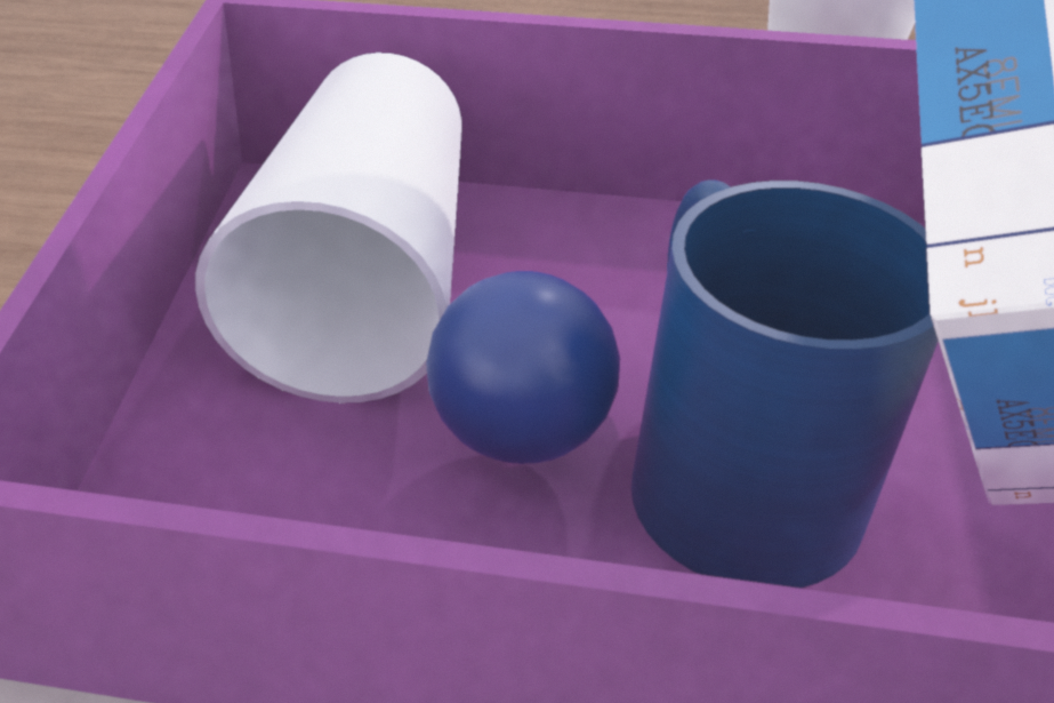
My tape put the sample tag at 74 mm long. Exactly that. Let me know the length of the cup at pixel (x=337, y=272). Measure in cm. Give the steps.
Distance from the camera ~ 41.4 cm
Endpoints: (287, 392), (399, 56)
Apparent span = sqrt((399 - 287)**2 + (392 - 56)**2) = 354 px
Focal length ~ 1200 px
Real span = distance from the camera * apparent span / focal length = 41.4 * 354 / 1200 = 12.2 cm
